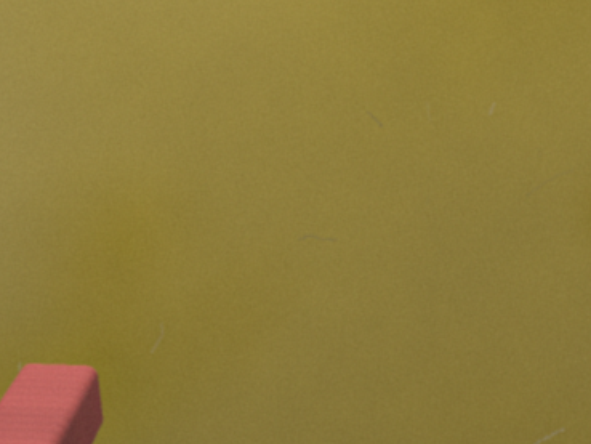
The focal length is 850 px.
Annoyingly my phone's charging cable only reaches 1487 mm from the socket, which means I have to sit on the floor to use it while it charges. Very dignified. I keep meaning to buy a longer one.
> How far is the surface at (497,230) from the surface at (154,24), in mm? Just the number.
125
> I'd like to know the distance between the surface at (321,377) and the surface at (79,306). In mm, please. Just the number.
74
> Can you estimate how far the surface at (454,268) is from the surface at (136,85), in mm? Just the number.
113
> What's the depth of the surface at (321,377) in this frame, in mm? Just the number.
261
